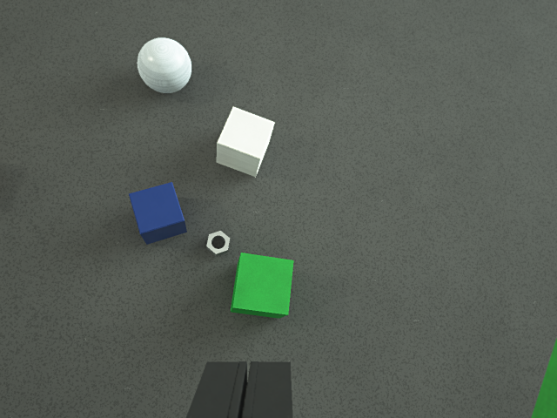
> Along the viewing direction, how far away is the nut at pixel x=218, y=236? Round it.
approximately 30 cm
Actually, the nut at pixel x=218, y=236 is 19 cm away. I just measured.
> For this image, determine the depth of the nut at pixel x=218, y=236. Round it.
19 cm
